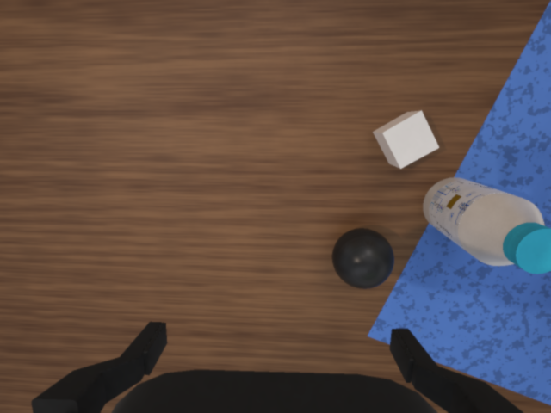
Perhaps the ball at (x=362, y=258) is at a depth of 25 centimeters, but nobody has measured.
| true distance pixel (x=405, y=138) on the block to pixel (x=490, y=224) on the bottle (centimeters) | 9 |
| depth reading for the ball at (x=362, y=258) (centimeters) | 27 |
